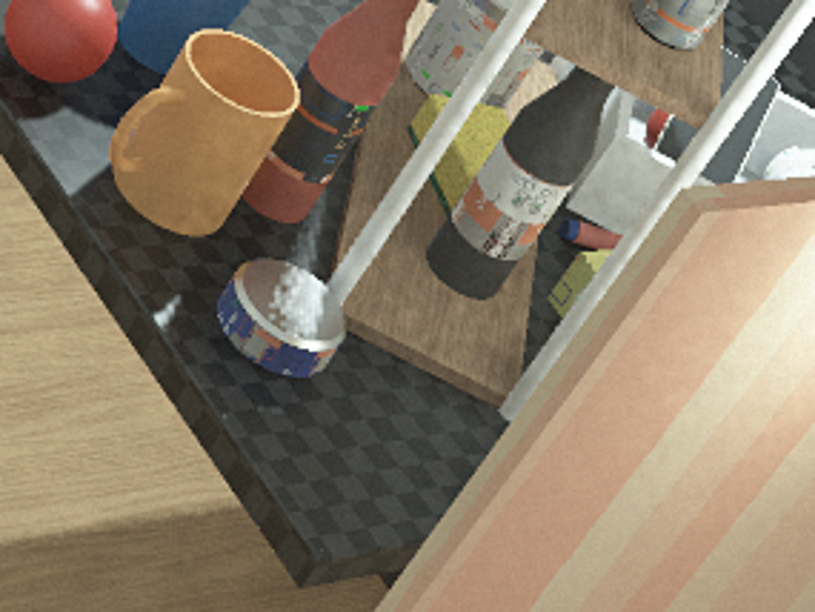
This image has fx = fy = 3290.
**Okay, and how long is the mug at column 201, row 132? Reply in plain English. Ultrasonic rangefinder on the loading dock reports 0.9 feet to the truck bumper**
The span of the mug at column 201, row 132 along its longest direction is 0.5 feet.

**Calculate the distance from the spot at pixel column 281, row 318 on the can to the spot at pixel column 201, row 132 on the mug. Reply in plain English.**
Measured in 3D, the distance from the spot at pixel column 281, row 318 on the can to the spot at pixel column 201, row 132 on the mug is 0.5 feet.

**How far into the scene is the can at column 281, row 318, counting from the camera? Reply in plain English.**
The depth of the can at column 281, row 318 is 7.2 feet.

